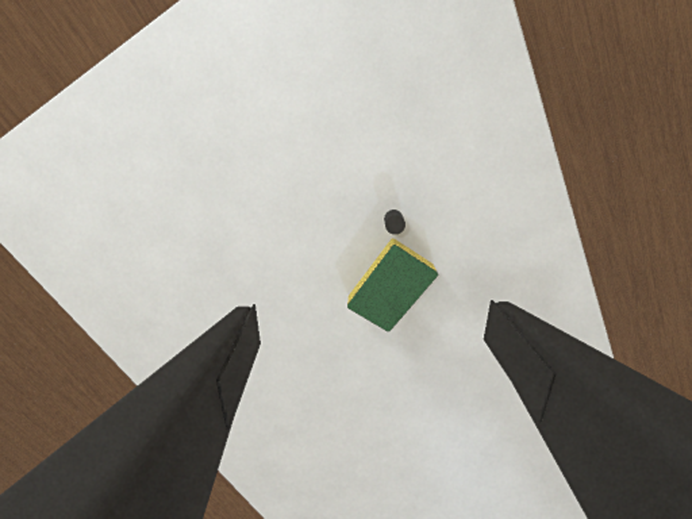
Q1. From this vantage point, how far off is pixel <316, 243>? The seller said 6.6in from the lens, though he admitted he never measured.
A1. 13.9in

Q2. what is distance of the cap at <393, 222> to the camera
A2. 12.4in

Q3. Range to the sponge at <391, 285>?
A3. 13.3in

